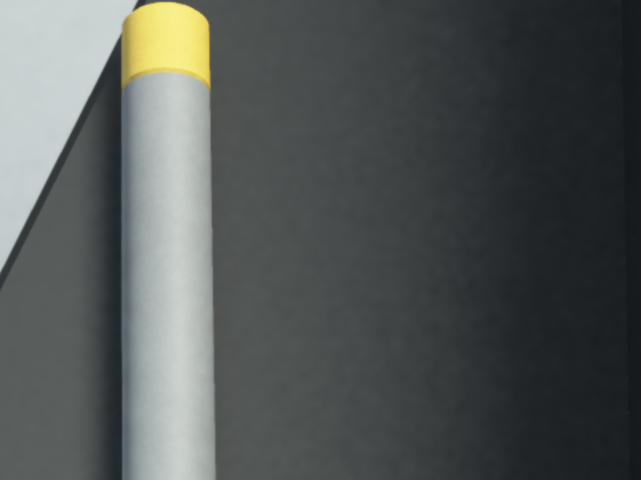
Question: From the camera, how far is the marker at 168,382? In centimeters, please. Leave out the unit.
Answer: 56.4

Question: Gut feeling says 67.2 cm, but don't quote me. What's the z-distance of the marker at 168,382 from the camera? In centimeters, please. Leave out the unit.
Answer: 56.4

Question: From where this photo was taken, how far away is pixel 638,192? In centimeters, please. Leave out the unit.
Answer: 58.1

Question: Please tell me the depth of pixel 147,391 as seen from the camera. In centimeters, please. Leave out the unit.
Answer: 56.4

